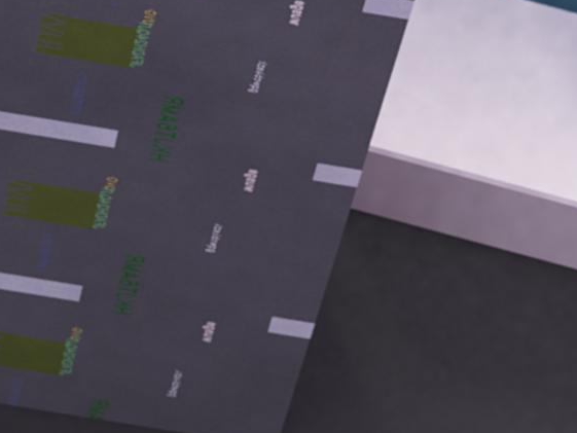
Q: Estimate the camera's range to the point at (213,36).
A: 100.6 cm
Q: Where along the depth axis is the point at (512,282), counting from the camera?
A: 116.6 cm
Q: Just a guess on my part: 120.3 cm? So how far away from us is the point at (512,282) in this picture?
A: 116.6 cm
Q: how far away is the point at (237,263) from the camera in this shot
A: 107.7 cm
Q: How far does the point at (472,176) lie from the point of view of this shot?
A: 114.6 cm
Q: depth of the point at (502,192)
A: 114.9 cm
